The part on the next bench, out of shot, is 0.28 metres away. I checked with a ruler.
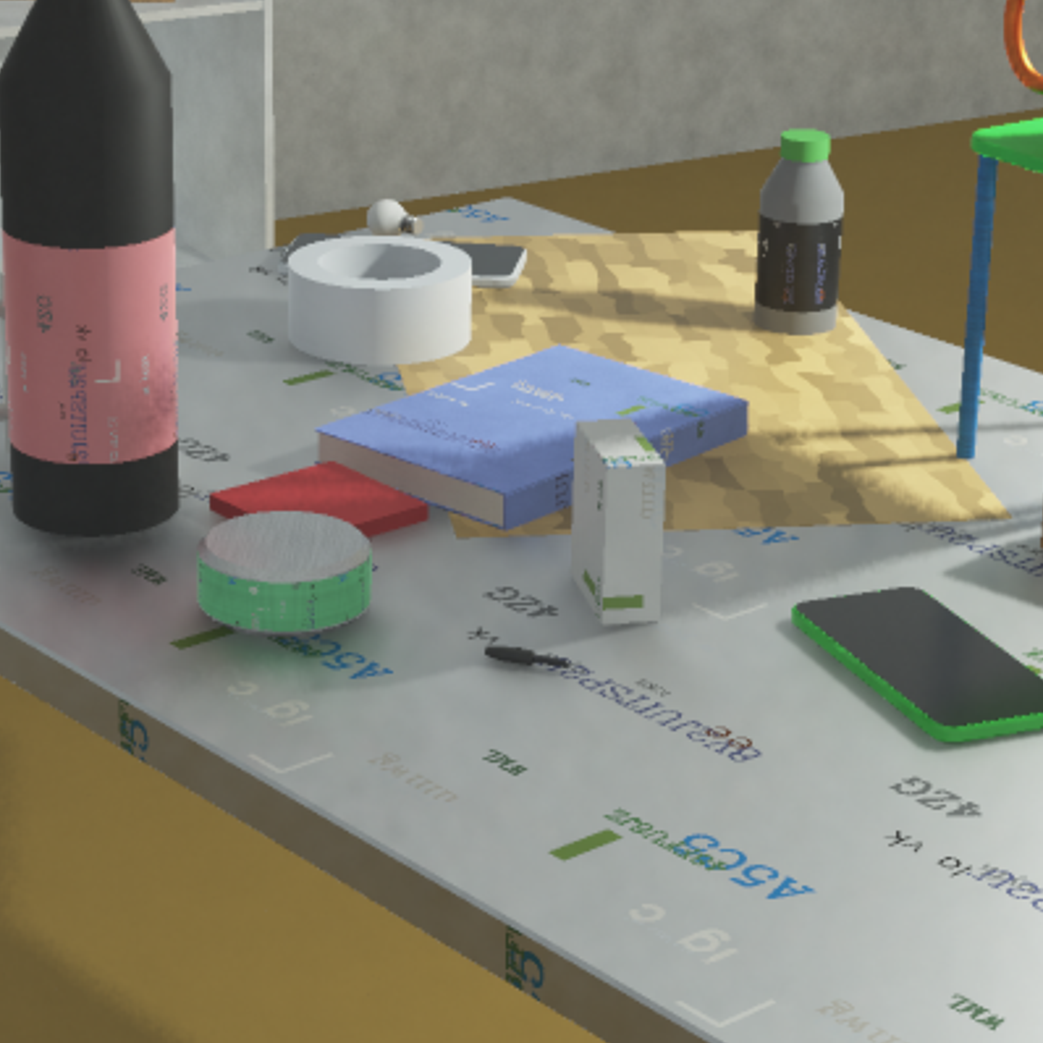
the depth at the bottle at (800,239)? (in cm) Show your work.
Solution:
Physical size ≈ 5.0 cm
Edge pixels: (758, 229), (839, 234)
Size in pixels = √((839 - 758)² + (234 - 229)²) = 81 px
Focal length ≈ 3110 px
Depth = focal length · physical size / size in pixels = 3110 · 5.0 / 81 = 192.0 cm
